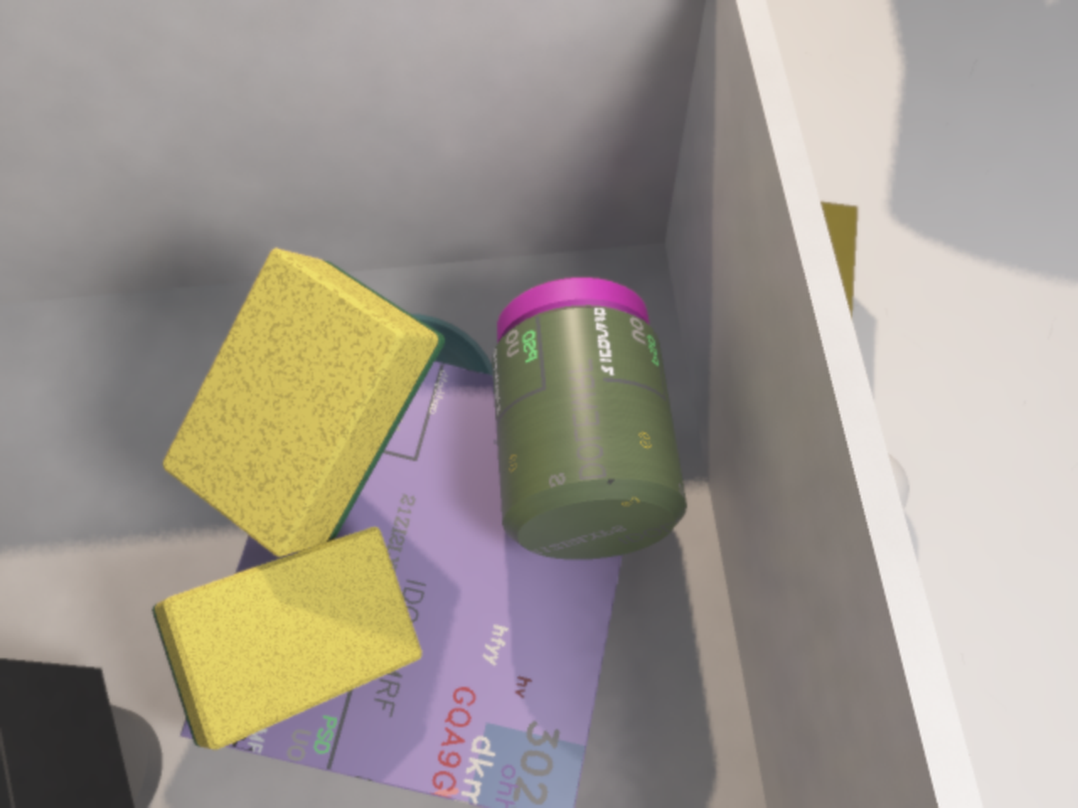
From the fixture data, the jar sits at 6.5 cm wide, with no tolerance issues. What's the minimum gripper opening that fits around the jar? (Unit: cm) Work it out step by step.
True size = 6.5 cm (given)
There's nothing to calculate: the width is 6.5 cm.
